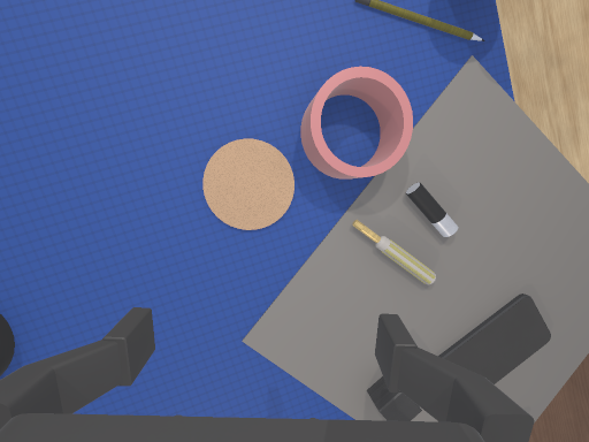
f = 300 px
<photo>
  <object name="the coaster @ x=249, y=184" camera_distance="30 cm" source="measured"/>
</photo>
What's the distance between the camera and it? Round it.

The stated value is 30 cm.

